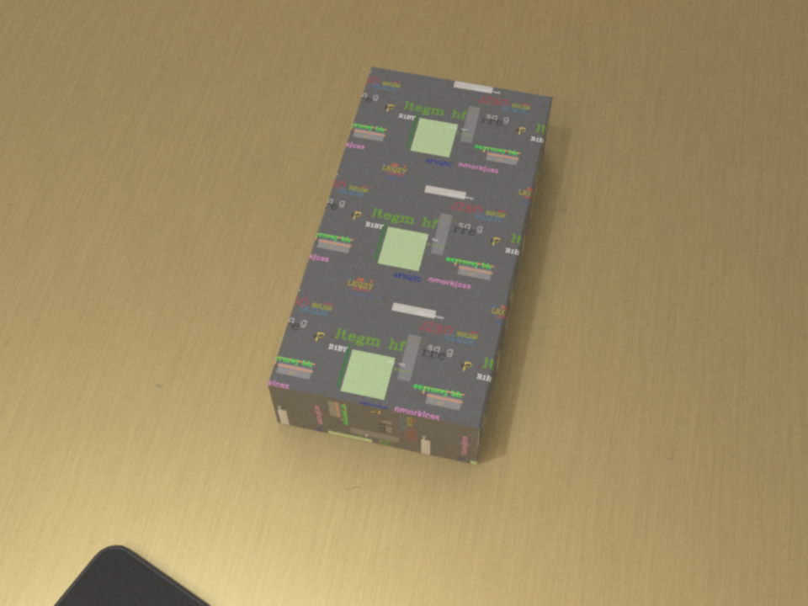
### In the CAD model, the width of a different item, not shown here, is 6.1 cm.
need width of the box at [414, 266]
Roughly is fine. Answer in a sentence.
It's about 9 cm across.

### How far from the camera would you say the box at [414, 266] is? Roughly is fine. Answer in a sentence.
The depth is 50 cm.

